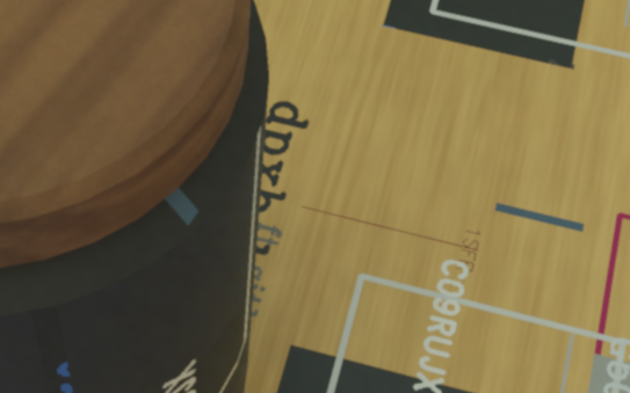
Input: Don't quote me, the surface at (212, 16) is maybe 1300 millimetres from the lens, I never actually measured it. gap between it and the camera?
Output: Roughly 187 millimetres.
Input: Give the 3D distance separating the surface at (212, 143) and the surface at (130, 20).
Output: Roughly 21 millimetres.
